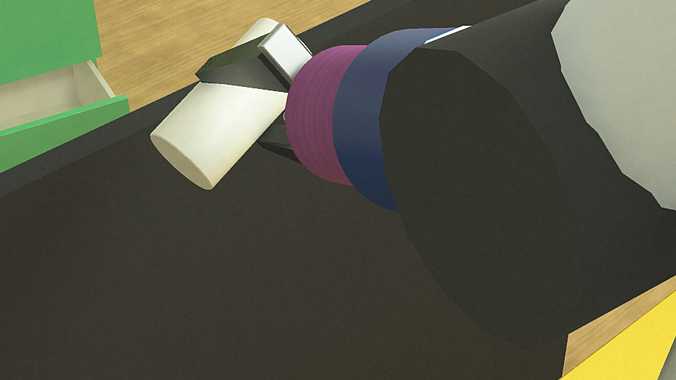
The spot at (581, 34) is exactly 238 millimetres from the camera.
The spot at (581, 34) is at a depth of 238 millimetres.
